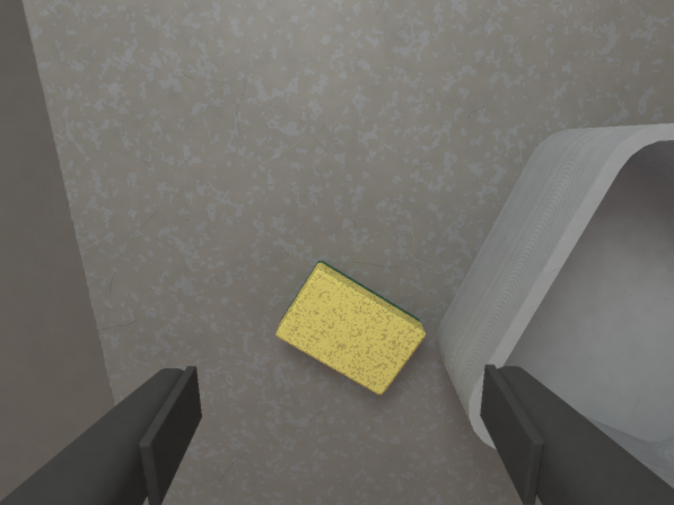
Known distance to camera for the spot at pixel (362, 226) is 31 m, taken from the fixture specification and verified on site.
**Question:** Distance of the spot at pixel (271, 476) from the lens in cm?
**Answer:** 35.6 cm

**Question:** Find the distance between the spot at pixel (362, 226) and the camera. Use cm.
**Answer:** That 31 m doesn't fit this picture. I'd estimate 30.6 cm.

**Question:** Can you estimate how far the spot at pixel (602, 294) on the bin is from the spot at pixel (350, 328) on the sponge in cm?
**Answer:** 17.9 cm

